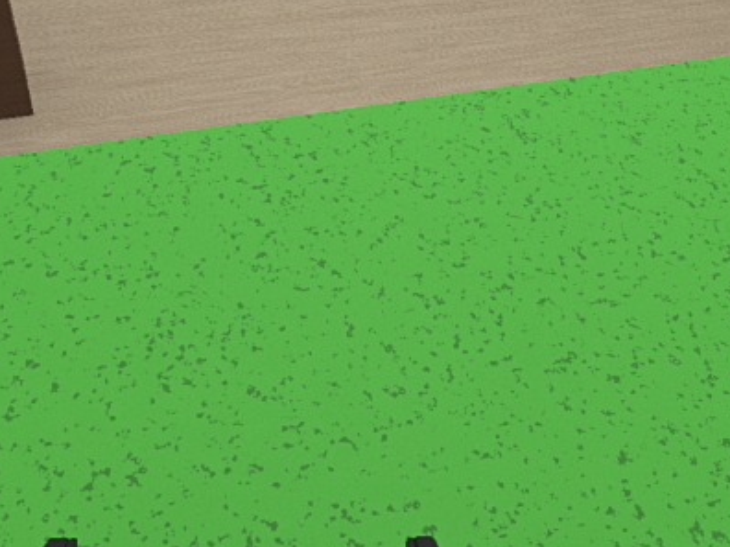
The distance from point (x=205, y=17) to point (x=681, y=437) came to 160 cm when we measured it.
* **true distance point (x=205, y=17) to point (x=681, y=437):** 160 cm
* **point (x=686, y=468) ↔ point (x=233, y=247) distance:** 13.4 cm
